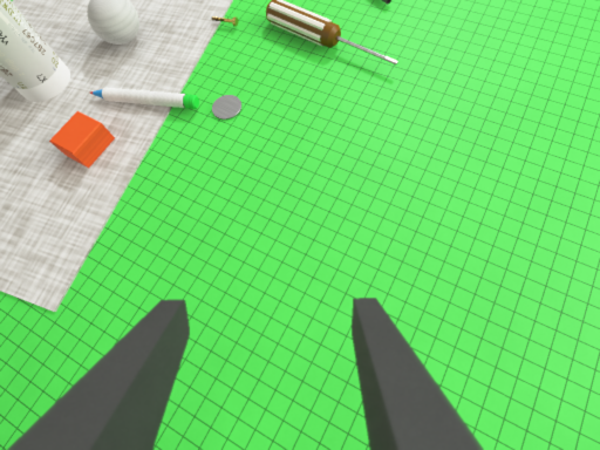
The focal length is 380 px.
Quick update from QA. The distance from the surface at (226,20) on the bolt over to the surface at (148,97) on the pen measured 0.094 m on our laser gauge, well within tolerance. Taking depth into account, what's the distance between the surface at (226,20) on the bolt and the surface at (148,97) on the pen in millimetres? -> The direct distance between the surface at (226,20) on the bolt and the surface at (148,97) on the pen works out to 94 millimeters.
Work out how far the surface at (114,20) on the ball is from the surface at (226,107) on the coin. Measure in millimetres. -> Straight-line distance, the surface at (114,20) on the ball to the surface at (226,107) on the coin: 111 millimeters.
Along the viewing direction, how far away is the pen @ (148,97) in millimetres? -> The depth of the pen @ (148,97) is 278 millimeters.
